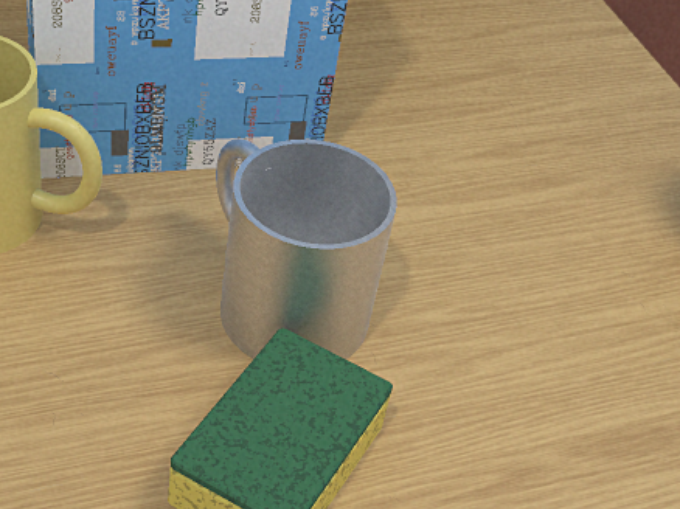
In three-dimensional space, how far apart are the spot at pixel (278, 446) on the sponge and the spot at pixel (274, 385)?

Approx. 3.4 cm.

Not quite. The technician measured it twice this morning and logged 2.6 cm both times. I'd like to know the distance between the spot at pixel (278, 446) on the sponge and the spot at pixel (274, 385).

2.6 cm.

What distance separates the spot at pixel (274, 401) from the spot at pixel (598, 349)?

Approx. 15 cm.

